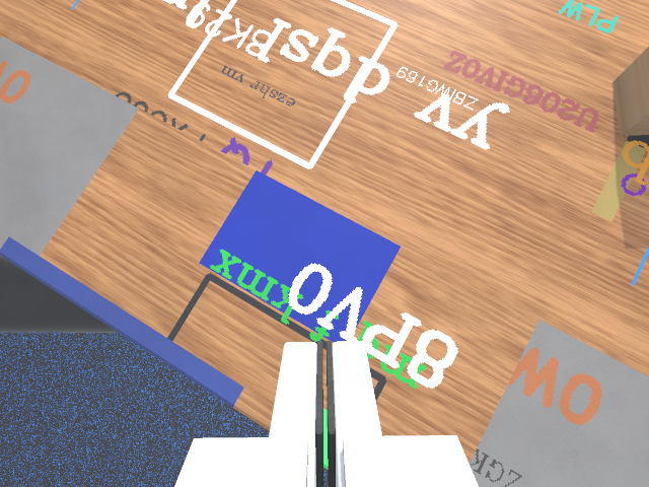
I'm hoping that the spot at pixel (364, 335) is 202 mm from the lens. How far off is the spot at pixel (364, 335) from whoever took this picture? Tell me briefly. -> Somewhere near 201 mm.
